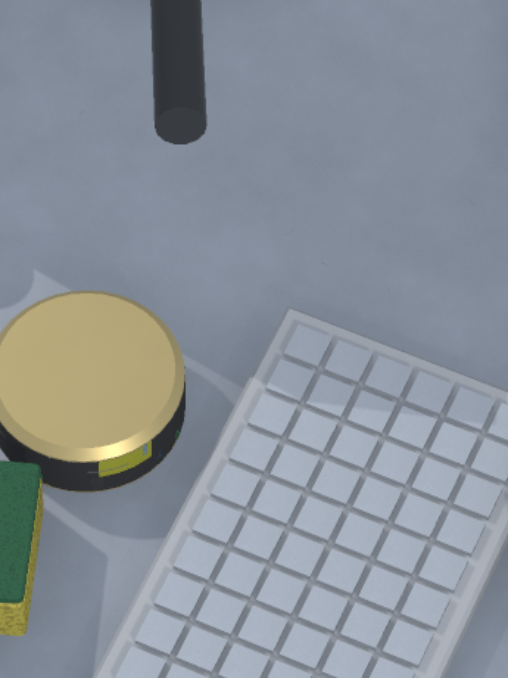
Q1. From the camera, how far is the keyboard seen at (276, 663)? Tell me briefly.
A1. Depth: 1.59 m.

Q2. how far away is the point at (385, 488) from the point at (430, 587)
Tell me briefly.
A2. Around 0.05 m, point to point.

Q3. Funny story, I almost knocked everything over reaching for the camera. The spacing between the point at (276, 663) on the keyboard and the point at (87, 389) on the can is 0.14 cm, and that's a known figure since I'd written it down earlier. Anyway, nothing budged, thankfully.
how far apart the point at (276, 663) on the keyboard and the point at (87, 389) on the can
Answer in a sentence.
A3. That 0.14 cm doesn't fit this picture. I'd estimate 0.14 m.

